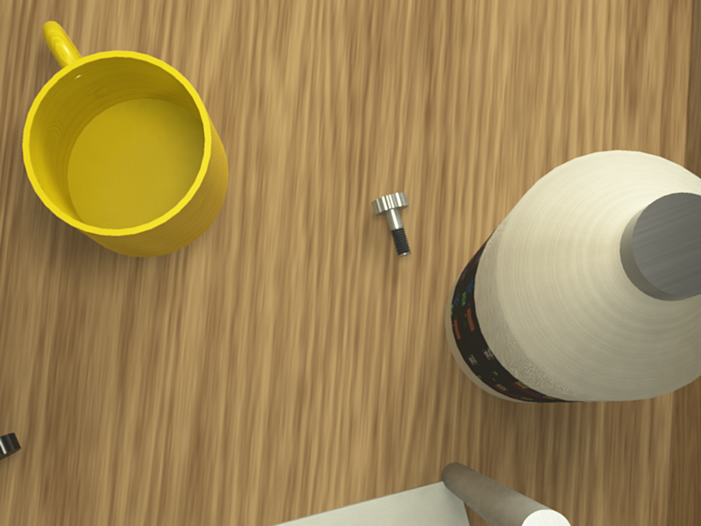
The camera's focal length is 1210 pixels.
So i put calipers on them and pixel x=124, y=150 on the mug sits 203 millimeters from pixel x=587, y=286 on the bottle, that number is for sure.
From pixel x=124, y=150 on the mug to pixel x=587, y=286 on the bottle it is 203 millimeters.
